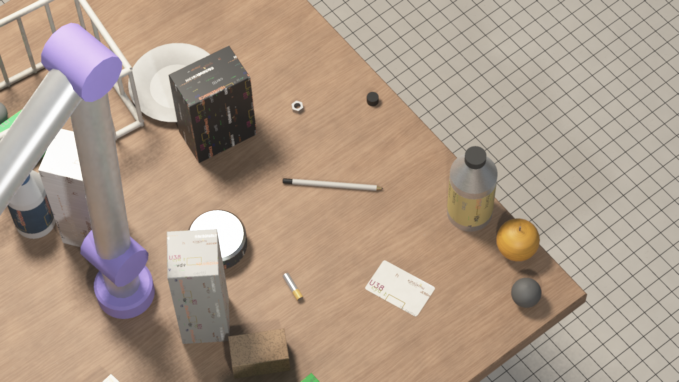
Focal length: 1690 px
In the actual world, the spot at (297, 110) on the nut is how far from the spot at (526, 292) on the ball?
About 46 cm.

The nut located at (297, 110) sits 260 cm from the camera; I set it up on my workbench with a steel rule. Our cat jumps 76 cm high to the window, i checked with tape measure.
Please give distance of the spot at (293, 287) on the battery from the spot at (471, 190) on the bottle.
About 29 cm.

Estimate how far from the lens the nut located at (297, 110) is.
260 cm.

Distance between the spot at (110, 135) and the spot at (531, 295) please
About 68 cm.

